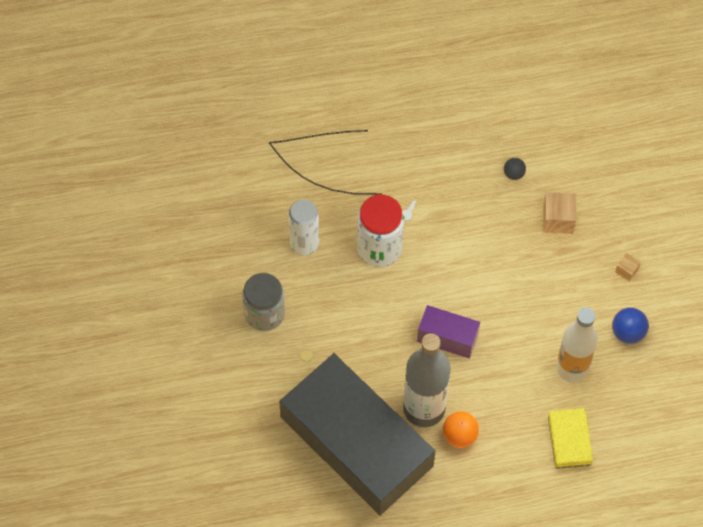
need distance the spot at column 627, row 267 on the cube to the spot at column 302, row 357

0.62 meters

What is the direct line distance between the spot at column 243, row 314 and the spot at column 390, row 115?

0.5 meters

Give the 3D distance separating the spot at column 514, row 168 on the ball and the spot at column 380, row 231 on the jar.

0.33 meters

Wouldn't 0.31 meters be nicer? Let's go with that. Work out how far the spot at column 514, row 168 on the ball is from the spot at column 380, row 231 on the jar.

0.33 meters

